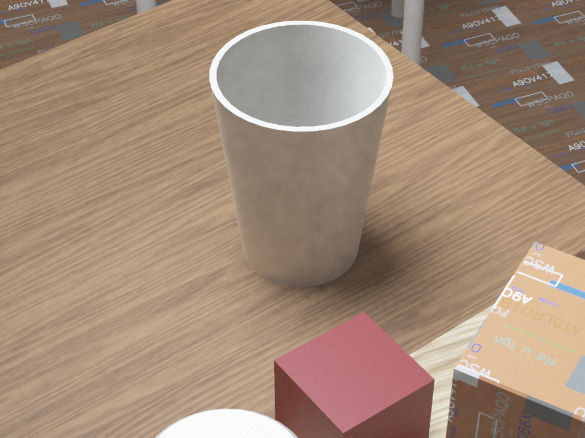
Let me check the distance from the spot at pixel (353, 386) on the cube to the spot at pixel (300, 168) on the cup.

0.101 meters

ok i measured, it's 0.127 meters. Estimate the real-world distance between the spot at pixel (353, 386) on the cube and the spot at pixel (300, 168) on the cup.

0.127 meters

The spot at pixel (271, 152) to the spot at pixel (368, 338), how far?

0.113 meters

